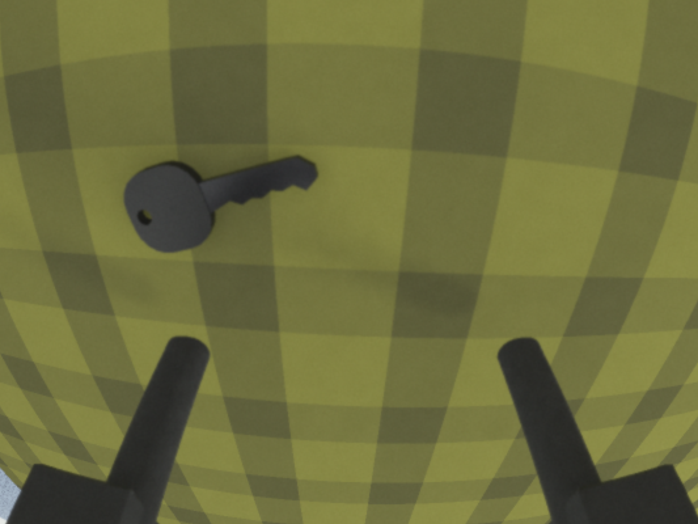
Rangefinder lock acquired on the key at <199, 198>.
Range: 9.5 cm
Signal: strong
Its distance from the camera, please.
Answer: That's 9.5 cm.
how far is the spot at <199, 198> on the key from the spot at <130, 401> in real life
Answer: It comes to 10 cm.
